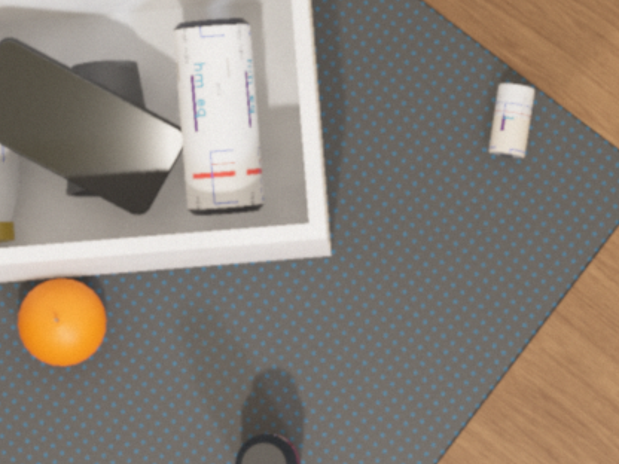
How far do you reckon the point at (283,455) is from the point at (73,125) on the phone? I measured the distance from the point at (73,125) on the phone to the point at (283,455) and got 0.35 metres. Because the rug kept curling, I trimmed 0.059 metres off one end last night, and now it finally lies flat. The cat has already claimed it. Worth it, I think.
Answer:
0.35 metres.
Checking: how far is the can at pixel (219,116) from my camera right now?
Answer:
About 2.35 metres.
